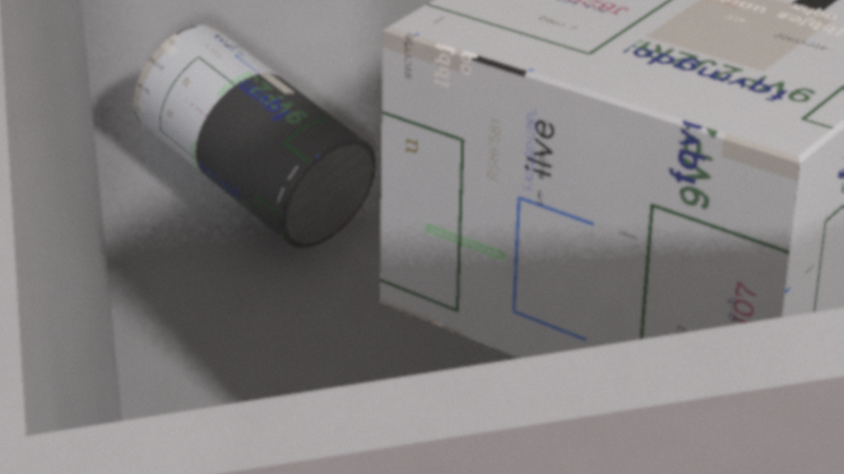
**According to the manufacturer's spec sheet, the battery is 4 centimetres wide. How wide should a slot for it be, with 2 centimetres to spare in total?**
6 centimetres

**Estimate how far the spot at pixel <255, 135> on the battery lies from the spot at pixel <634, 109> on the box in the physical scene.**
21 centimetres

